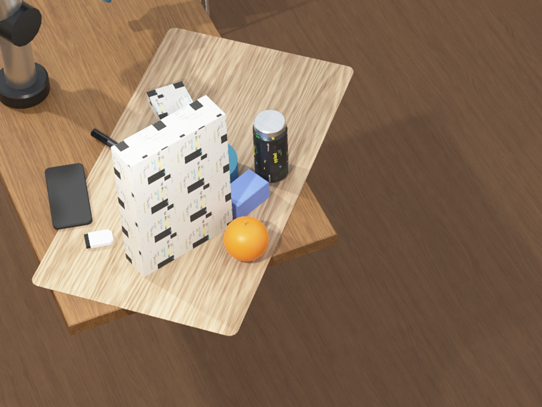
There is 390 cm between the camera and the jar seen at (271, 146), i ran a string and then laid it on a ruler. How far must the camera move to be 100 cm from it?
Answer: 290 cm
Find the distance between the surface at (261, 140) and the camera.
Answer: 389 cm
